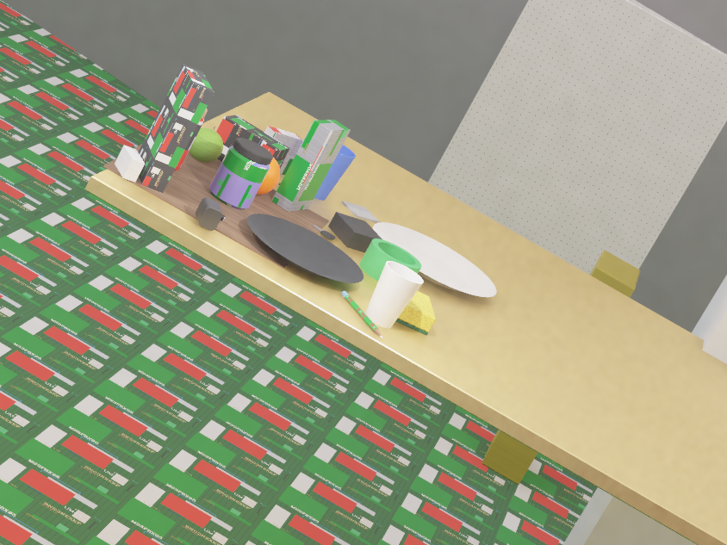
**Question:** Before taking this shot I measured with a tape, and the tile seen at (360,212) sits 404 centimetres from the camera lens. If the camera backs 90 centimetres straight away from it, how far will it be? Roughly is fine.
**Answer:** It works out to 494 centimetres.

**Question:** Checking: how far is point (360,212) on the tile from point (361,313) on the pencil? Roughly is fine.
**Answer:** It comes to 63 centimetres.

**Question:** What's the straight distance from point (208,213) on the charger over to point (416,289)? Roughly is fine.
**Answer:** It comes to 38 centimetres.

